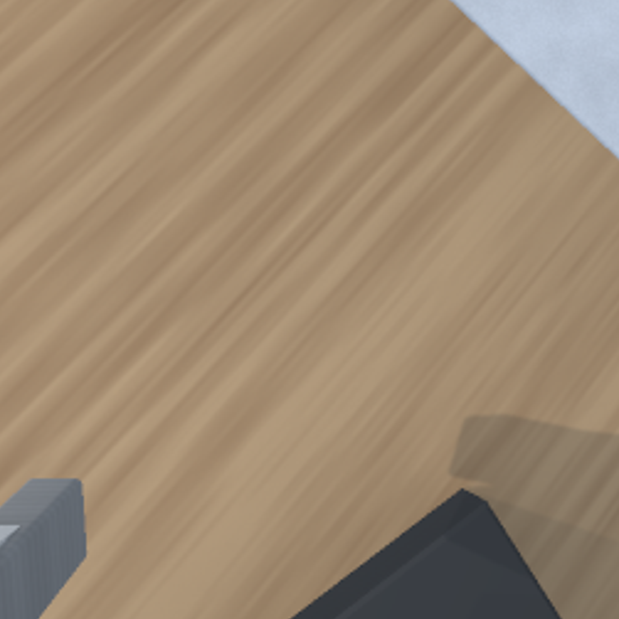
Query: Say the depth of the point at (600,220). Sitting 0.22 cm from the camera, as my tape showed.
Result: That 0.22 cm doesn't fit this picture. I'd estimate 0.22 m.
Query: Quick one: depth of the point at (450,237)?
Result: About 0.21 m
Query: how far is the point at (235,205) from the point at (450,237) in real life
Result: About 0.05 m
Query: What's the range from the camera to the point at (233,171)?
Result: About 0.21 m
